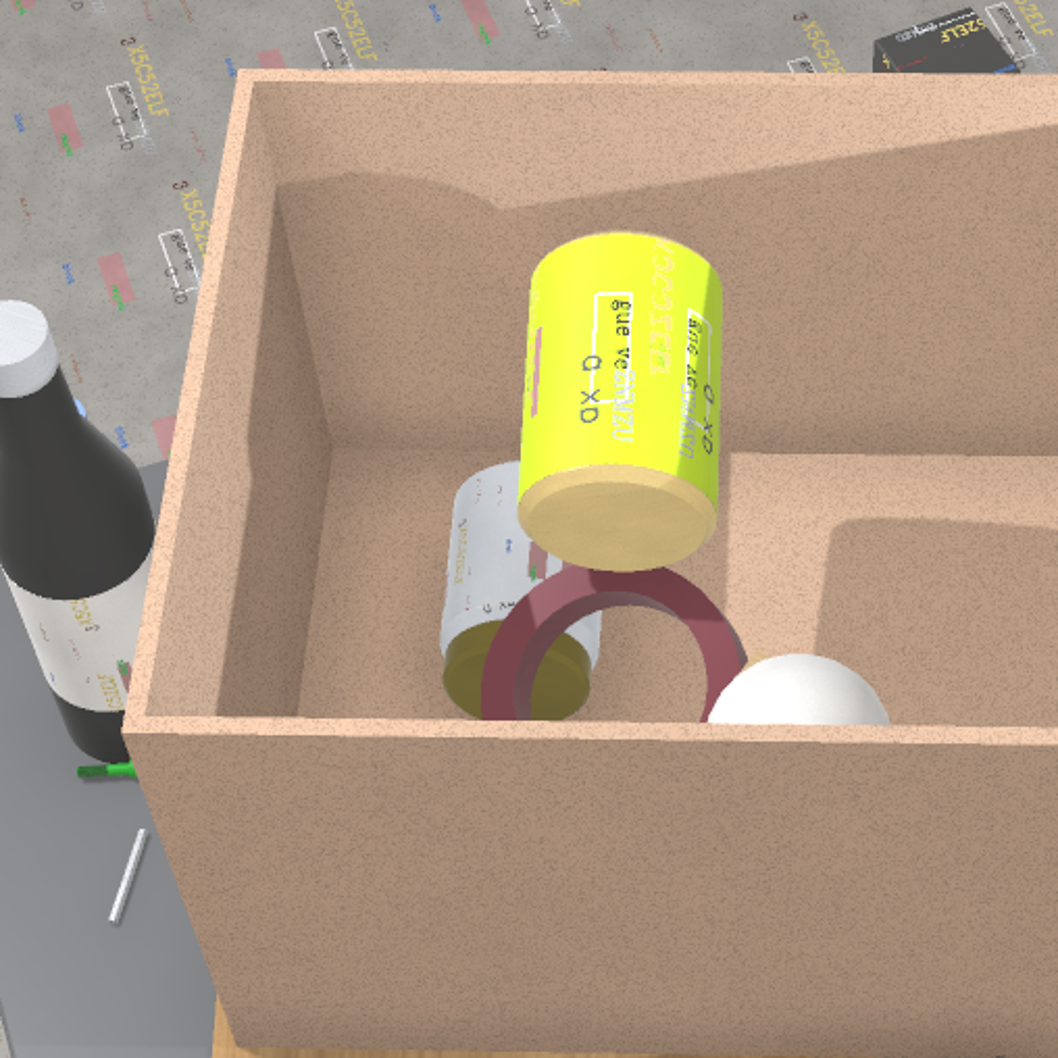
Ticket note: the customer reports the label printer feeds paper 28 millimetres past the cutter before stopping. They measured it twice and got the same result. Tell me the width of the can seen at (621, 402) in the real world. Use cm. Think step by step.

Depth ≈ 101.1 cm
Endpoints: (526, 397), (720, 402)
Apparent span = √((720 - 526)² + (402 - 397)²) = 194 px
Focal length ≈ 2730 px
Actual span = depth · apparent span / focal length = 101.1 · 194 / 2730 = 7.2 cm
